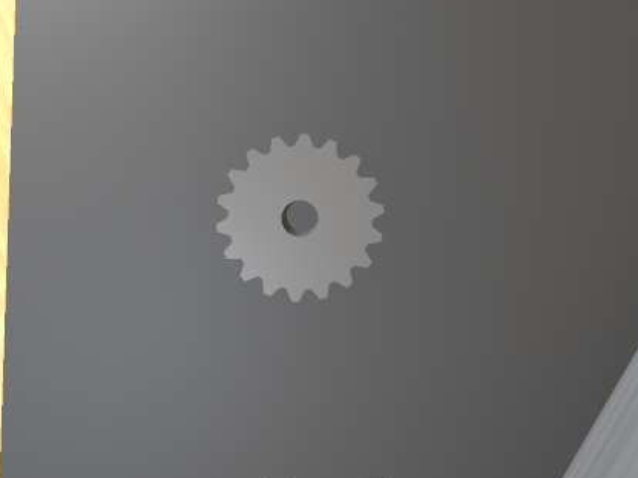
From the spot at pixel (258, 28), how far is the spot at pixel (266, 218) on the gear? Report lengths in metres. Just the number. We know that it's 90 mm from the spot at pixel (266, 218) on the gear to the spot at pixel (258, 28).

0.09

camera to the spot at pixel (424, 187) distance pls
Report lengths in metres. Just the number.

0.253

